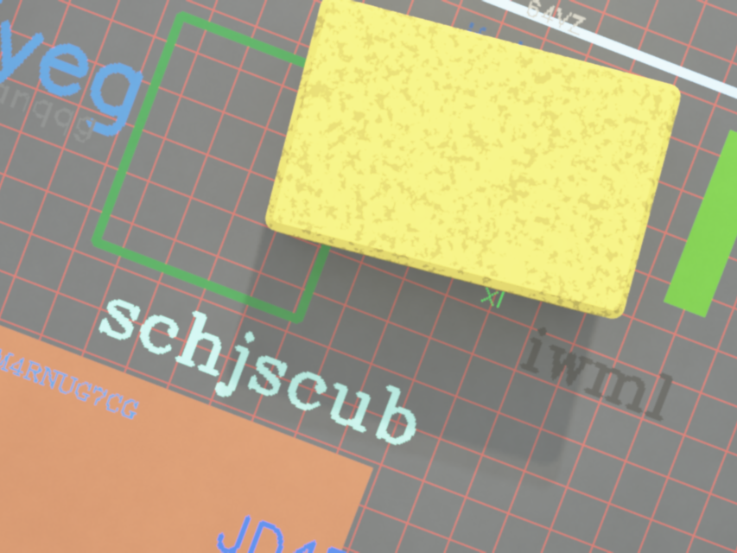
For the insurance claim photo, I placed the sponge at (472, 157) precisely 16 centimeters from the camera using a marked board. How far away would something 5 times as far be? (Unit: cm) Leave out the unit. 80
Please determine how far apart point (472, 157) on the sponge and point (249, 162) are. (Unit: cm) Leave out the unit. 4.7
